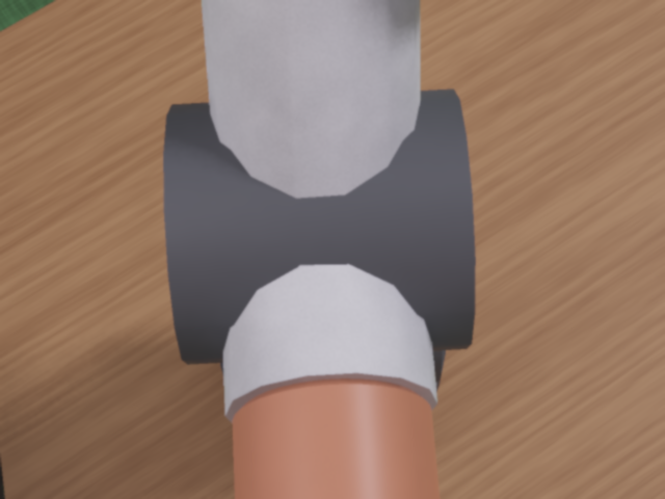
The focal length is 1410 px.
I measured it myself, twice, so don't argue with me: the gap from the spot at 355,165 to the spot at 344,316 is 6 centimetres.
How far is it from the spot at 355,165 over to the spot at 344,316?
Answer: 6 centimetres
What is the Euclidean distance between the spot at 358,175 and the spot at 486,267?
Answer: 43.3 centimetres
